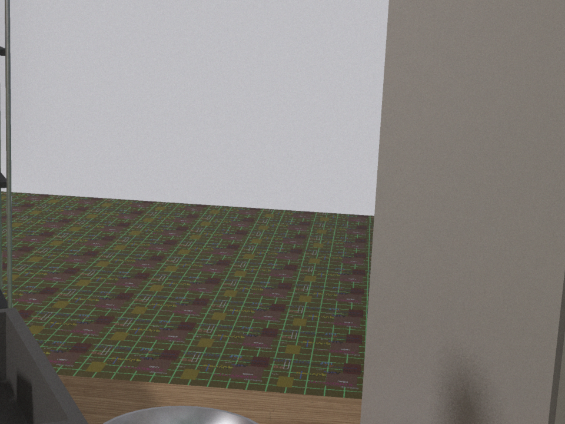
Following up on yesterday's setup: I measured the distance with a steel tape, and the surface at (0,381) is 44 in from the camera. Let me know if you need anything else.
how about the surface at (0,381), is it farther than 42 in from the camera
Yes.
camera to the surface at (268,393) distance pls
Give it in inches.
The depth is 45 in.
